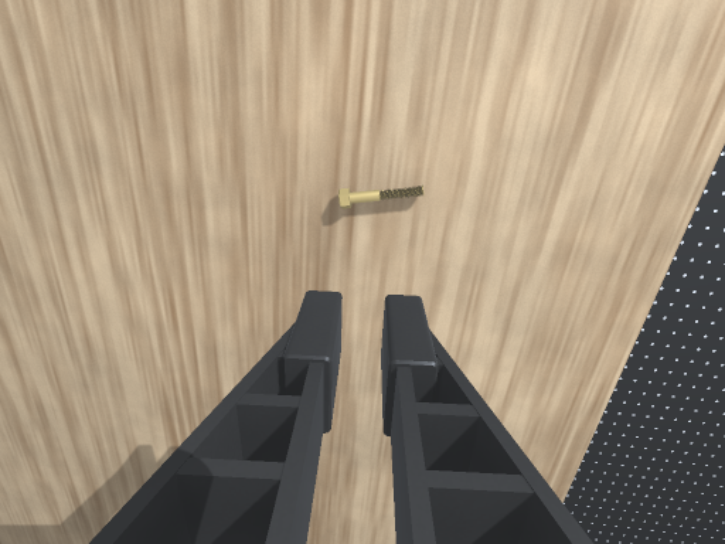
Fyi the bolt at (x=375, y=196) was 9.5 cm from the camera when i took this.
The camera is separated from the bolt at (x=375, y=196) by 9.5 cm.
